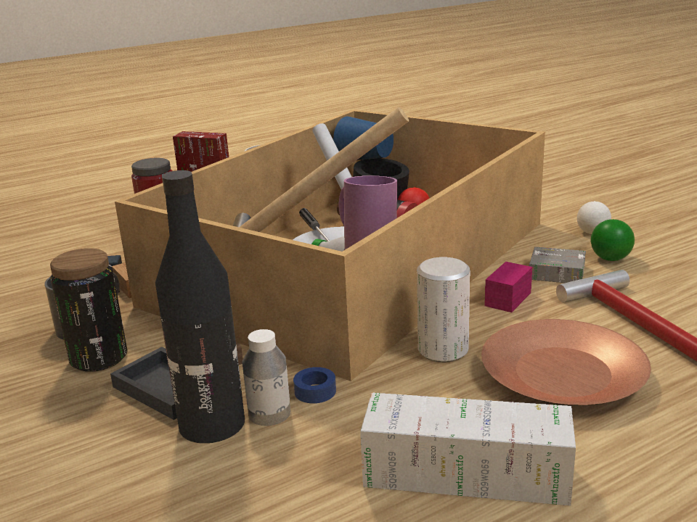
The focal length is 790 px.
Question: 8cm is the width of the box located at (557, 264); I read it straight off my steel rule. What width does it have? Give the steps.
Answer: Physical span ≈ 8.0 cm (from the question)
Answer: 8.0 cm
